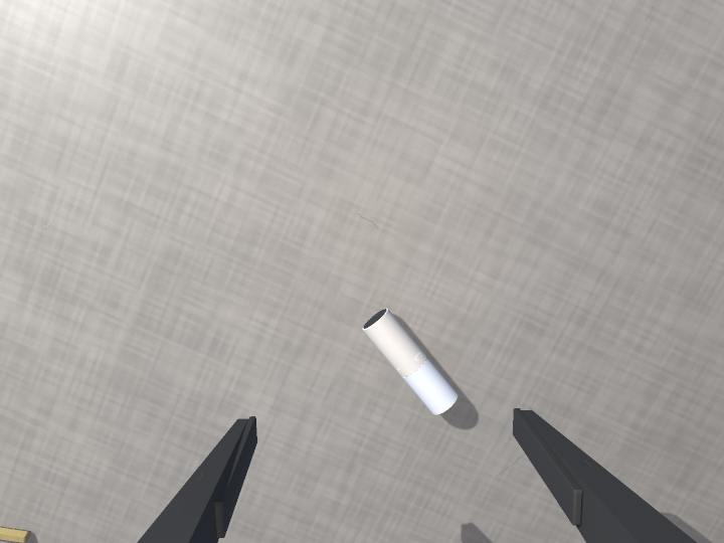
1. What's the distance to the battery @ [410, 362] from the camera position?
Roughly 0.224 m
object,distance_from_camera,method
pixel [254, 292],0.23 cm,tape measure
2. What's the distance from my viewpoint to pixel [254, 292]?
0.23 cm can't be right. It looks like about 0.234 m.
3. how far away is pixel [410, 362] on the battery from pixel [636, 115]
Roughly 0.14 m
